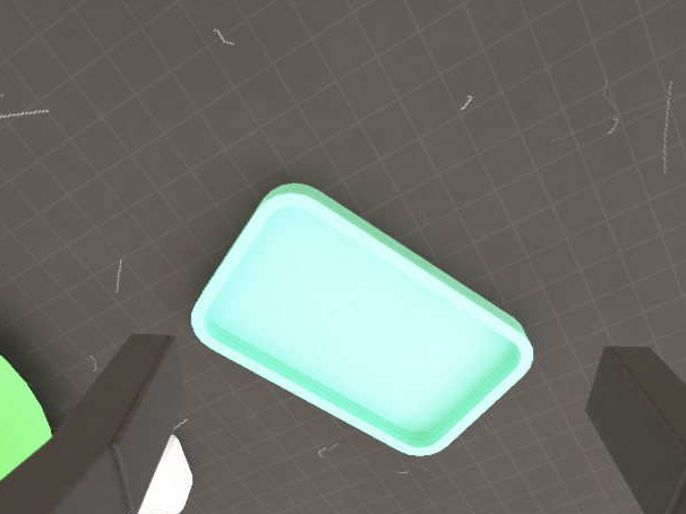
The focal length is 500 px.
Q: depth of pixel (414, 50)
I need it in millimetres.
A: About 187mm.
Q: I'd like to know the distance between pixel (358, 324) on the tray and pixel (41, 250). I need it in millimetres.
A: Estimated: 150mm.
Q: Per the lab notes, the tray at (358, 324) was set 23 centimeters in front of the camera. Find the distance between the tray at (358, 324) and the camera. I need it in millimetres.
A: The camera is 230mm from the tray at (358, 324).
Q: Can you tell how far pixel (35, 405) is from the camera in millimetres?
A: 237mm from the camera.
